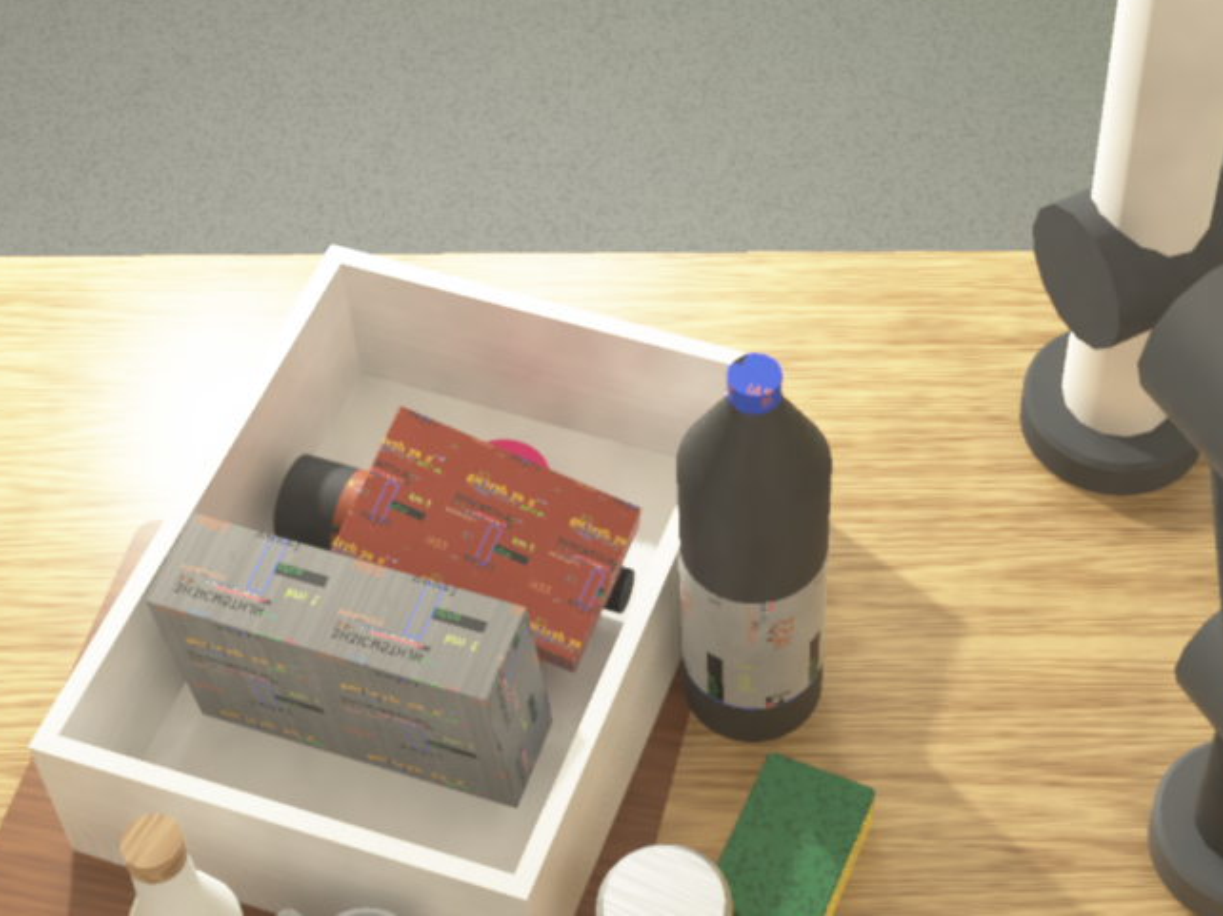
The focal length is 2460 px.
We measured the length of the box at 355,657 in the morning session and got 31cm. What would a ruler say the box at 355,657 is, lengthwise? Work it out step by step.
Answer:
True span ≈ 31.0 cm, as given
No estimate is needed, so the answer is 31.0 cm.
